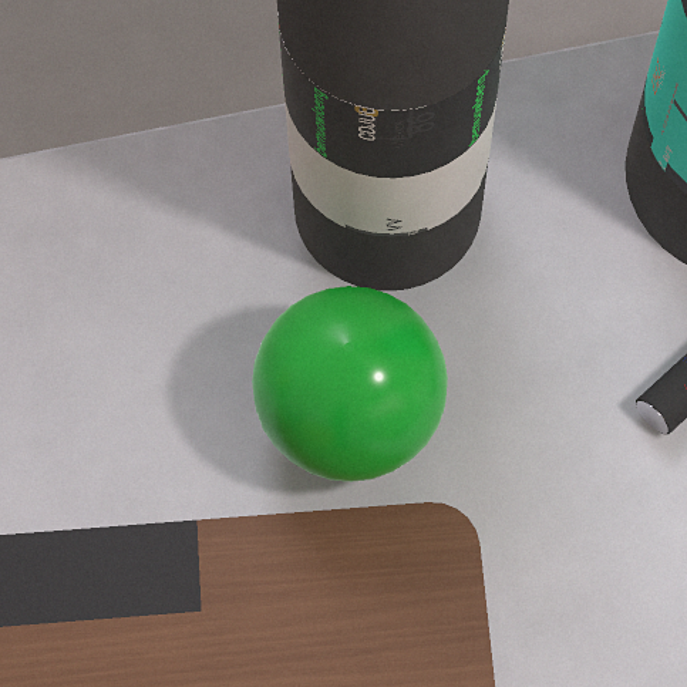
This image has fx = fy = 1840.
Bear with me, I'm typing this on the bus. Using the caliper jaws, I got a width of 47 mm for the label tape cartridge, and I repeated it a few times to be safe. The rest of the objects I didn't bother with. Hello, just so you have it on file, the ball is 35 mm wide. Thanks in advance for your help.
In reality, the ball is 35 mm wide.
